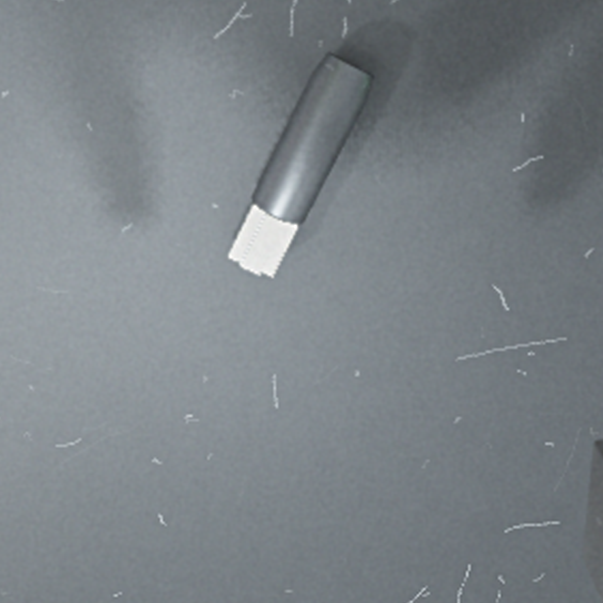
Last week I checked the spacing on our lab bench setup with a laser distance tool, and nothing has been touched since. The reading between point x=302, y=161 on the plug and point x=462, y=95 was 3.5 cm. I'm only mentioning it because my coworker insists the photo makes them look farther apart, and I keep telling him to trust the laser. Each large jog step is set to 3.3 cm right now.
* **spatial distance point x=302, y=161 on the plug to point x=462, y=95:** 3.5 cm
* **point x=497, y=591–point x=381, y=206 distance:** 10.6 cm
